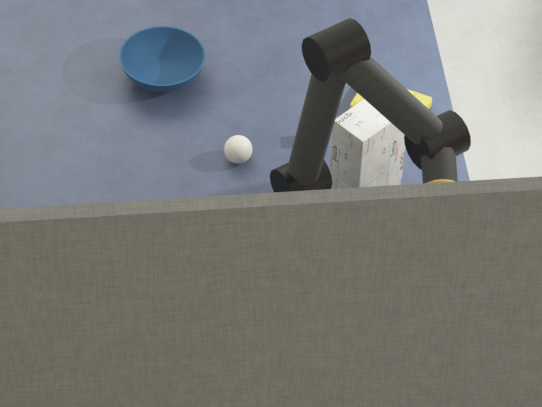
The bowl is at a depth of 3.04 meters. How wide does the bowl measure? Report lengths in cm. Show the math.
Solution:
Distance from the camera = 304.0 cm (from the question)
Opposite edges: (119, 59), (205, 59)
Apparent size = 205 - 119 = 86 px
Focal length ~ 1830 px
Actual size = distance from the camera * apparent size / focal length = 304.0 * 86 / 1830 = 14.3 cm
